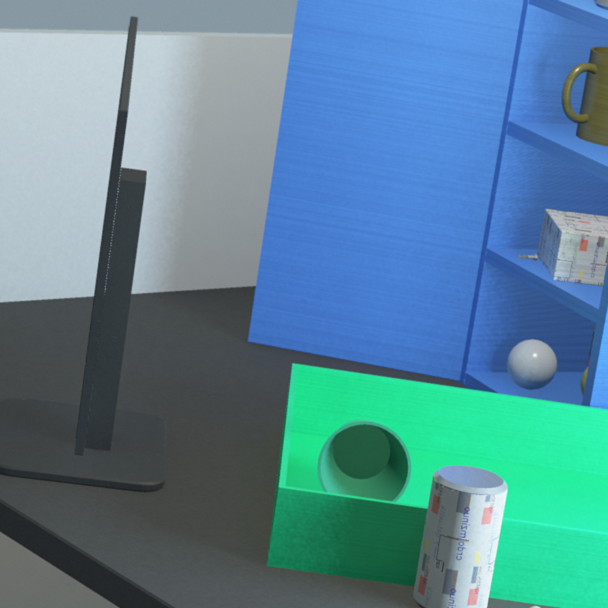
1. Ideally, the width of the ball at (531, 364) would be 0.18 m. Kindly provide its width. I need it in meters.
I'd say 0.06 m.
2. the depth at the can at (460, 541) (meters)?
I'd estimate 2.29 m.
